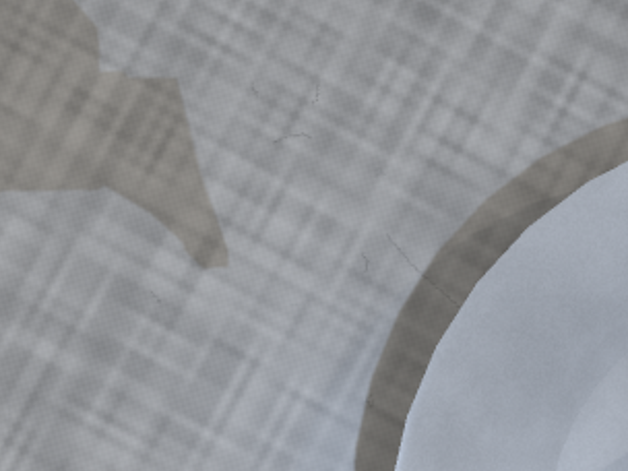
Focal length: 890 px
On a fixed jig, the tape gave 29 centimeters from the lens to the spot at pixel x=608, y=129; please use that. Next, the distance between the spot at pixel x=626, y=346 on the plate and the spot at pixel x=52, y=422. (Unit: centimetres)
17
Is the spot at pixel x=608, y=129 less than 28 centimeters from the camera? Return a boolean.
False
